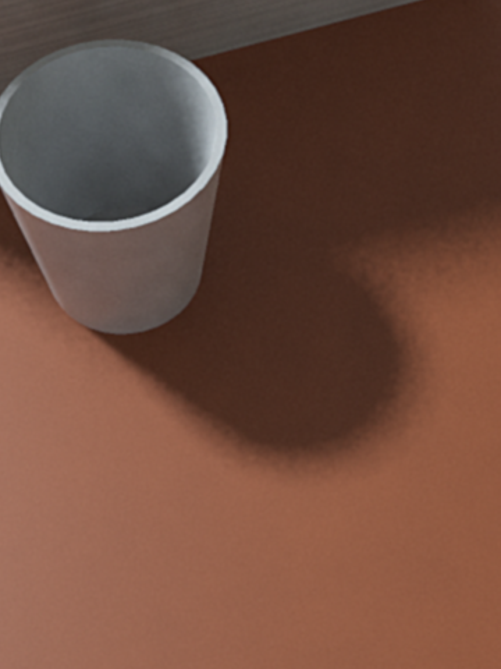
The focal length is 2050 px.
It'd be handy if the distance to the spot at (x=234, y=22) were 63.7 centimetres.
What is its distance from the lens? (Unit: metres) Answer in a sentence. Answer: The camera depth at the spot at (x=234, y=22) is 0.743 metres.
